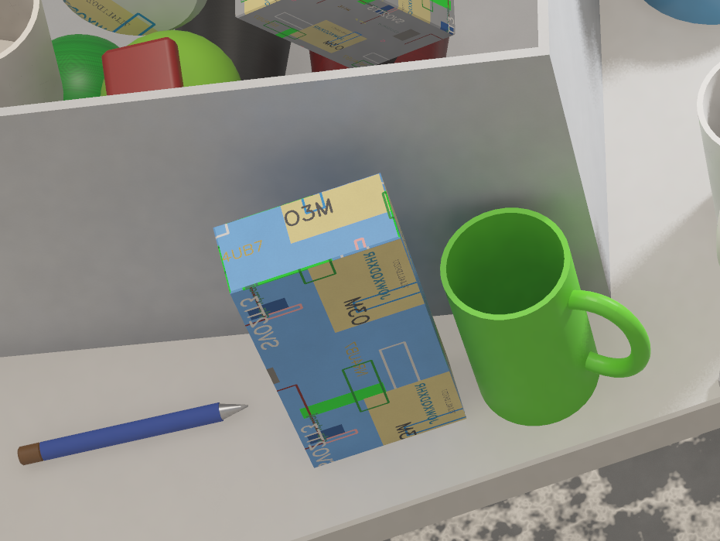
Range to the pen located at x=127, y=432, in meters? 1.41 m
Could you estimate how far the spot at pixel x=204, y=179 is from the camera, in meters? 1.31 m
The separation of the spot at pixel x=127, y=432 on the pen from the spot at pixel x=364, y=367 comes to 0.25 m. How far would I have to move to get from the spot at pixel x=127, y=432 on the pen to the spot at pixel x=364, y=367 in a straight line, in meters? 0.25 m
